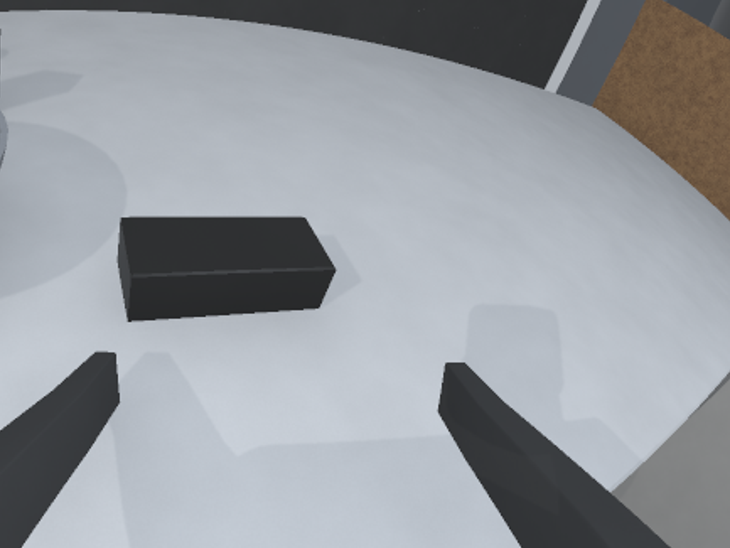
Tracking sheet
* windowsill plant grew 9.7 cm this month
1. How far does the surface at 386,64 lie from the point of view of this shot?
55.8 cm
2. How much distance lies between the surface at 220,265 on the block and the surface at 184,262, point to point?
1.2 cm
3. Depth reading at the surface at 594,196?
47.9 cm
